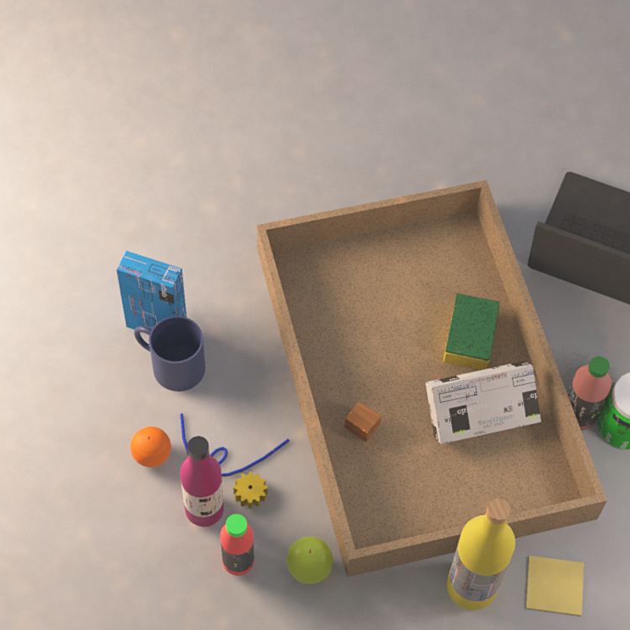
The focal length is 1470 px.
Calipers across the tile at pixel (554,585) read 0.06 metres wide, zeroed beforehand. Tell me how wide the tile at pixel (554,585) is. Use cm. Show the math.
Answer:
True size ≈ 6.0 cm (your figure)
There's nothing to calculate: the width is 6.0 cm.
